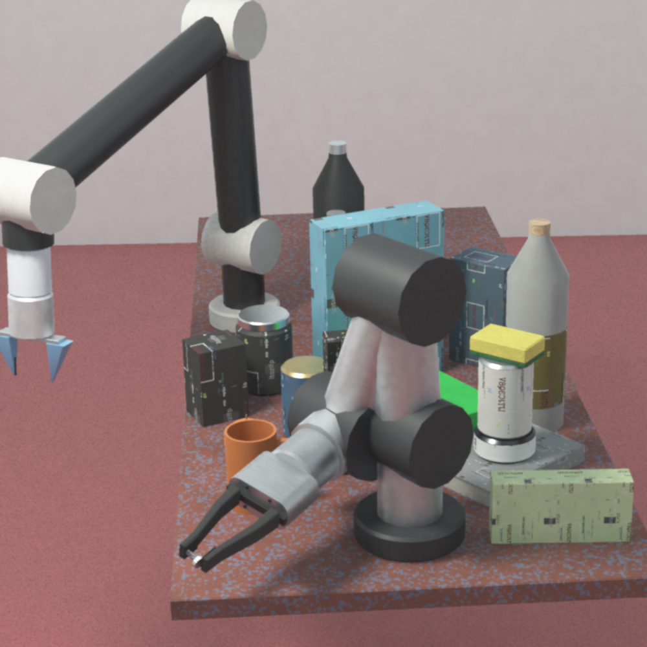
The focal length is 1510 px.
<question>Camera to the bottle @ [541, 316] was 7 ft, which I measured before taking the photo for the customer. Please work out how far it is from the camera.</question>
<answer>7 ft</answer>
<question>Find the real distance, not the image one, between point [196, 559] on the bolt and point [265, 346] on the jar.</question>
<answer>2.1 ft</answer>
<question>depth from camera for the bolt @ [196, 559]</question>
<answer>5.6 ft</answer>
